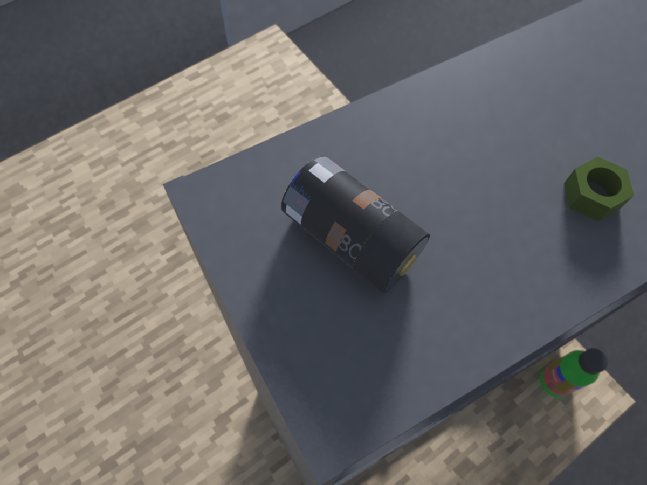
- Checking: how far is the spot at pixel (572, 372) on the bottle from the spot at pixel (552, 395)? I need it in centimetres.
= 9.3
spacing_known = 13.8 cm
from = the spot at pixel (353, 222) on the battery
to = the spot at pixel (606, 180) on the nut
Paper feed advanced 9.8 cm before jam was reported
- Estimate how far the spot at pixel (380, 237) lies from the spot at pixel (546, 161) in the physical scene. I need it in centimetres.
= 11.7
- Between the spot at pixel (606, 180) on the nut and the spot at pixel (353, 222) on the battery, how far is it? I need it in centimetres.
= 13.8
